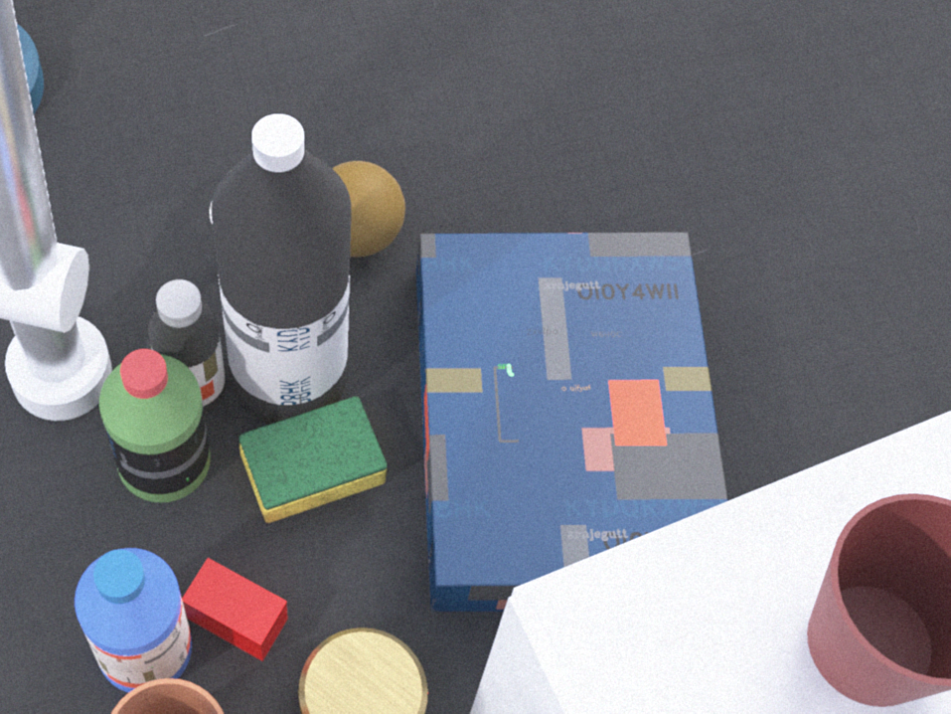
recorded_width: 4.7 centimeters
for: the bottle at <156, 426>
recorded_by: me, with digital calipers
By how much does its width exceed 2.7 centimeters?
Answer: 2 centimeters
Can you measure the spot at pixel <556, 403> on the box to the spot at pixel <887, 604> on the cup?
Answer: 25.5 centimeters
